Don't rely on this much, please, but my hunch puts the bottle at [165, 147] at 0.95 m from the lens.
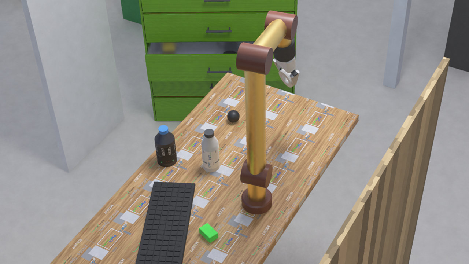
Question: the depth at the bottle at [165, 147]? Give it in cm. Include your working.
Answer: Real span ≈ 6.3 cm
Edge pixels: (155, 147), (175, 144)
Apparent span = √((175 - 155)² + (147 - 144)²) = 20 px
Focal length ≈ 750 px
Distance from the camera = focal length × real span / apparent span = 750 × 6.3 / 20 = 236.2 cm
